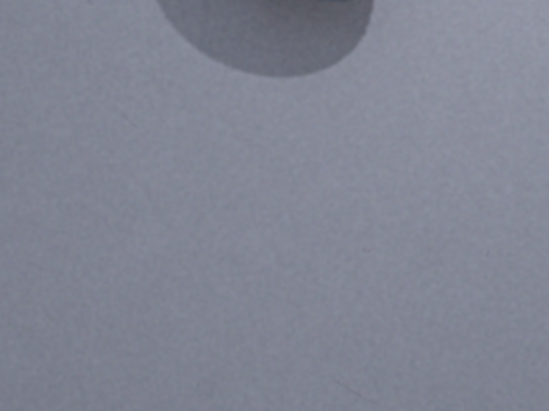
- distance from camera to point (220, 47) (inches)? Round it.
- 16 inches.
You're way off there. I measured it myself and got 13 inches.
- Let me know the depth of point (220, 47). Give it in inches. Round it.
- 13 inches.
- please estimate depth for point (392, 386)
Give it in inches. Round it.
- 11 inches.
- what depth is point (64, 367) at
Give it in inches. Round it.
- 10 inches.
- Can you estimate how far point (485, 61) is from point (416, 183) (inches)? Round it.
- 3 inches.
